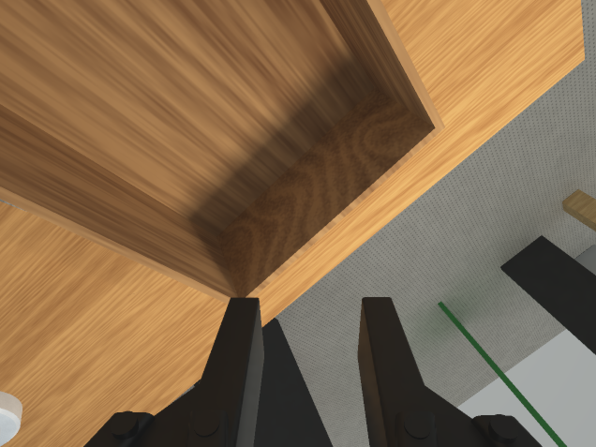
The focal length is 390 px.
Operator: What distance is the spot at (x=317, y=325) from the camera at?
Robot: ~2150 millimeters.
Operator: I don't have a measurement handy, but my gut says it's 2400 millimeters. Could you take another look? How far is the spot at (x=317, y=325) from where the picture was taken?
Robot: ~2150 millimeters.
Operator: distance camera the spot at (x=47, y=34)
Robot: ~238 millimeters.
